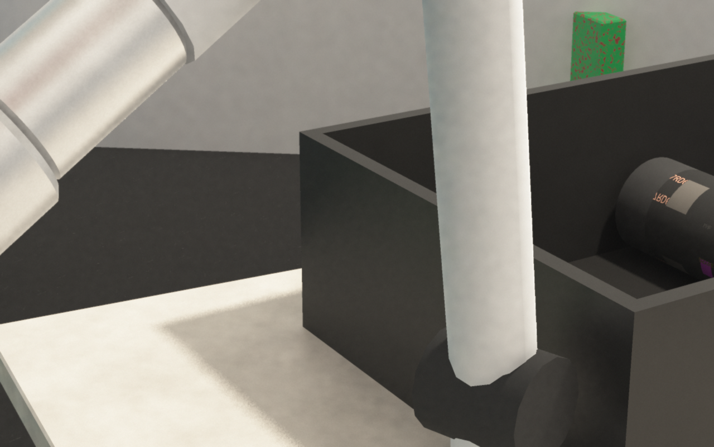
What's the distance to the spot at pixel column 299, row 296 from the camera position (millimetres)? 1322 millimeters
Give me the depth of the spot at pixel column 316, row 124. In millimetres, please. 3786 millimeters
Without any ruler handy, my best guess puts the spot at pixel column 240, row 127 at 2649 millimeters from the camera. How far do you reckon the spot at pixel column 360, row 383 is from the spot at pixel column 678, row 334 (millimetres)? 326 millimeters
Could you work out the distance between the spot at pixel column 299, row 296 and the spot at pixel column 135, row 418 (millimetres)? 245 millimeters
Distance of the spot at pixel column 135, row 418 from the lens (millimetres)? 1119 millimeters
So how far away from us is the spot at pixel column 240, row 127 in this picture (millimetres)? 3812 millimeters
